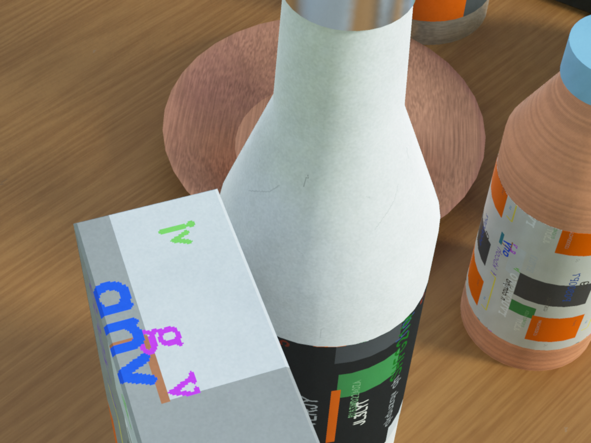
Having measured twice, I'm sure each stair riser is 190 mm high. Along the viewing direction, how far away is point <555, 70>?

542 mm

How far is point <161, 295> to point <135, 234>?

18 mm

